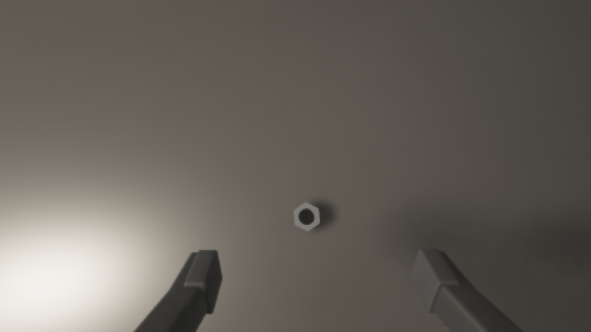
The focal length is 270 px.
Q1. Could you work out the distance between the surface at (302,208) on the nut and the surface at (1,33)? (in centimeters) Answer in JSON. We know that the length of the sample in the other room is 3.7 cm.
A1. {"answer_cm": 29}

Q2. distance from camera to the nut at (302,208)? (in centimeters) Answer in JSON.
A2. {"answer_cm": 17}

